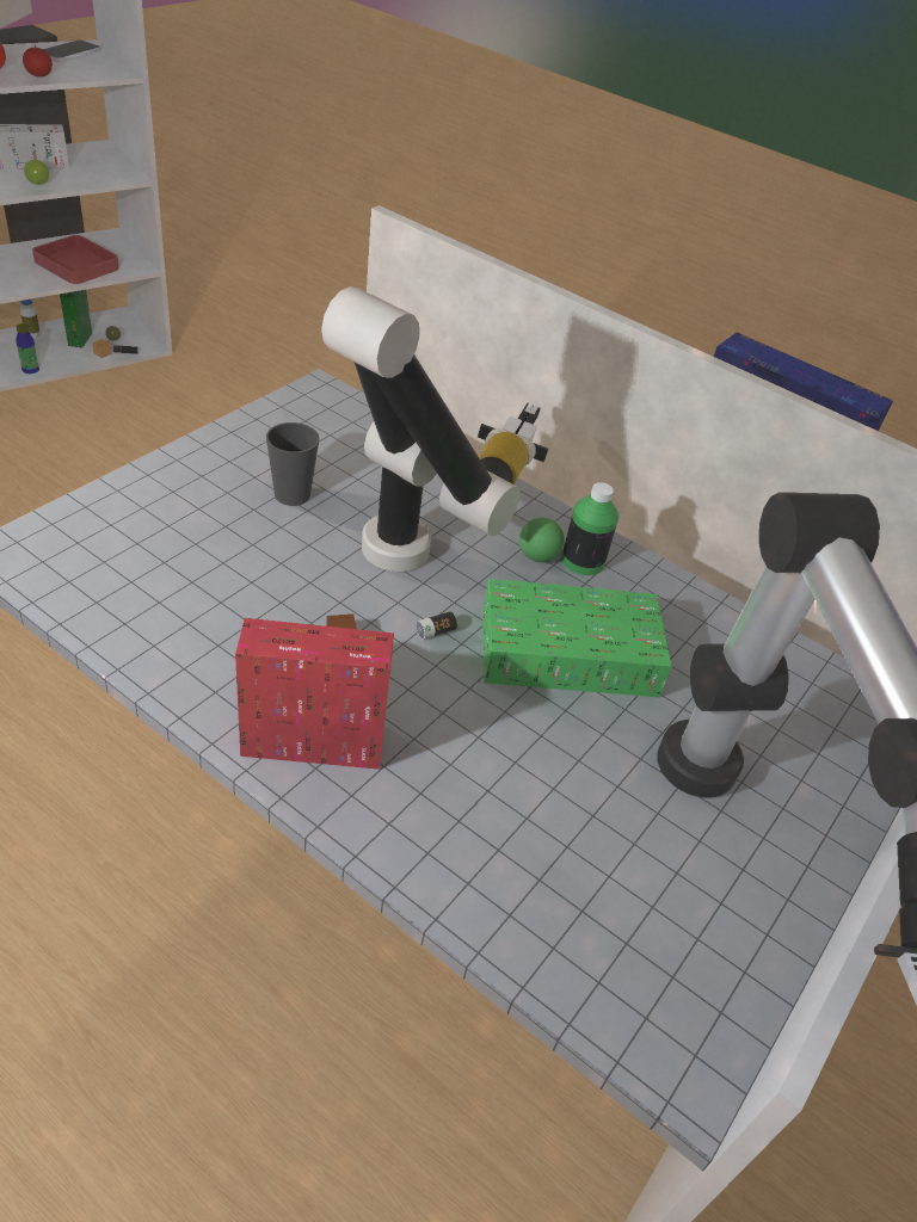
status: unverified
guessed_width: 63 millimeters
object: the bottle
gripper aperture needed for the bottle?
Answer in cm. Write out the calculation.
Depth ≈ 143.6 cm
Endpoints: (570, 523), (612, 534)
Apparent span = √((612 - 570)² + (534 - 523)²) = 43 px
Focal length ≈ 990 px
Physical span = depth × apparent span / focal length = 143.6 × 43 / 990 = 6.2 cm
